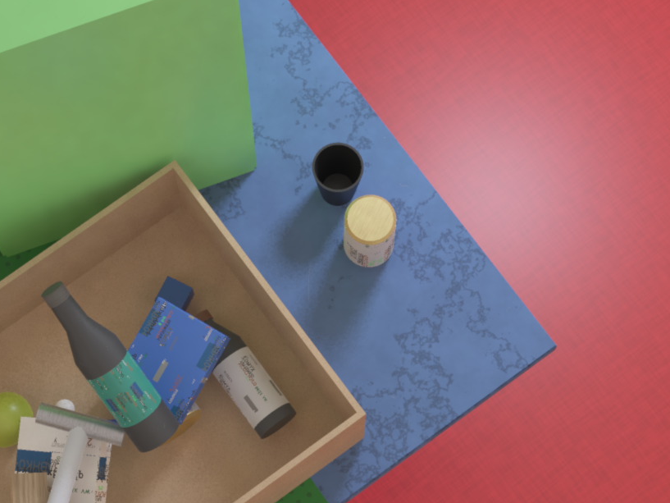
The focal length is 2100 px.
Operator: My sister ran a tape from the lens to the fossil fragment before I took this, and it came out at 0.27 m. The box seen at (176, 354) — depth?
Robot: 2.62 m
